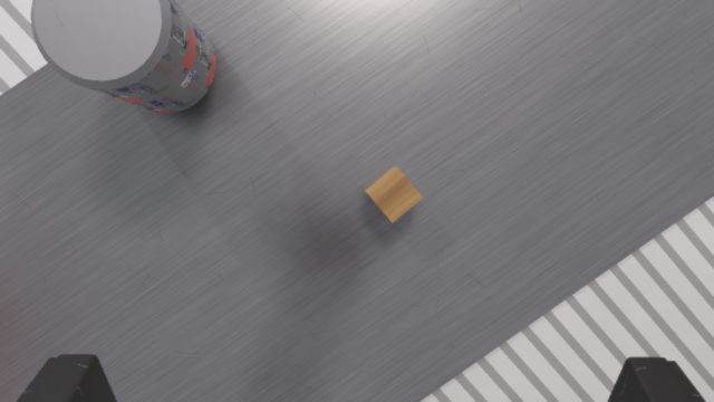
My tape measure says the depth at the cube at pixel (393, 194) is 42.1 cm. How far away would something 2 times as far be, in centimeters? 84.2
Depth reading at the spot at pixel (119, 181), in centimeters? 44.2
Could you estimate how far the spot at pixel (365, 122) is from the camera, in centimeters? 45
